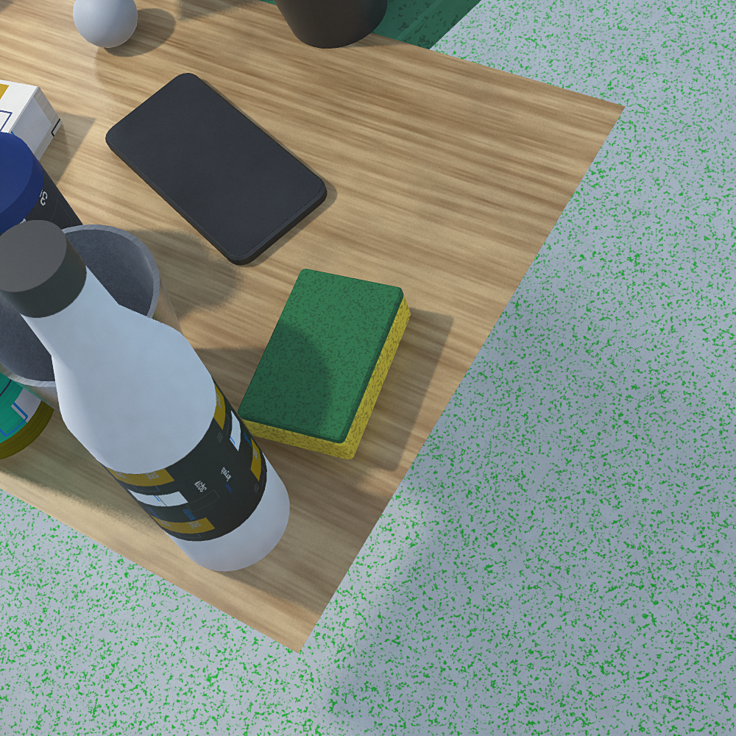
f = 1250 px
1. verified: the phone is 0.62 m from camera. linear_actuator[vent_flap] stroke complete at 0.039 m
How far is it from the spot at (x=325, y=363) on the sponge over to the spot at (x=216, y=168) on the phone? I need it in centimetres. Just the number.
14.3
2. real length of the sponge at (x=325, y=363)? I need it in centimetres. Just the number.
7.9
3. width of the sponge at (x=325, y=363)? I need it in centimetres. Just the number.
5.3
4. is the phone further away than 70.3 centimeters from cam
no
